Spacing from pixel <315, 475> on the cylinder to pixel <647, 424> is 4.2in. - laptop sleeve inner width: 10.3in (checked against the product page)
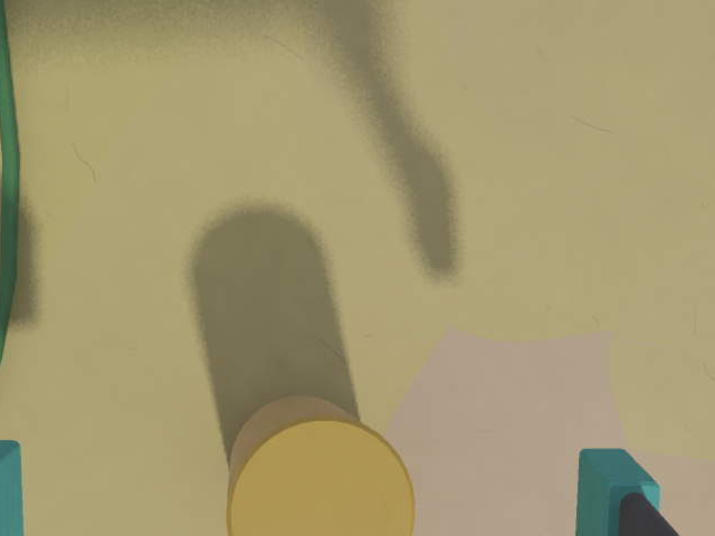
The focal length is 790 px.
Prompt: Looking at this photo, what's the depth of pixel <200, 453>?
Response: About 7.4in

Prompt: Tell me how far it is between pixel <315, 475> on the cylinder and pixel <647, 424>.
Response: 4.2in

